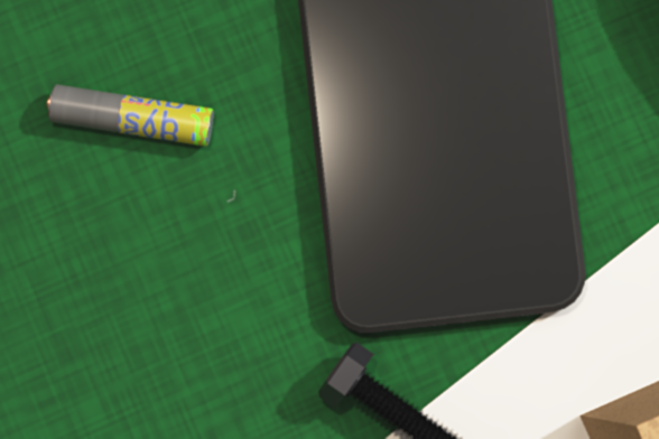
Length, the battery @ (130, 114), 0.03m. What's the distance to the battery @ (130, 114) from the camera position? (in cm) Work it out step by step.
Actual size = 3.0 cm, as given
Edge pixels: (47, 102), (211, 127)
Apparent size = sqrt((211 - 47)^2 + (127 - 102)^2) = 166 px
Focal length: about 1980 px
Distance from the camera = focal length * actual size / apparent size = 1980 * 3.0 / 166 = 35.8 cm
